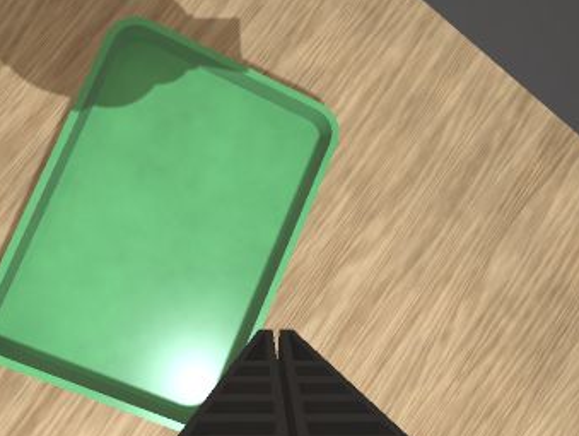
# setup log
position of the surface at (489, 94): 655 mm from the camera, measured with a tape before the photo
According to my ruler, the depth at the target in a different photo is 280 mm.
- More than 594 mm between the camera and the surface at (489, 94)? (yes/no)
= Yes
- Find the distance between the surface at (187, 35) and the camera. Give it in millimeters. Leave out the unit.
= 564
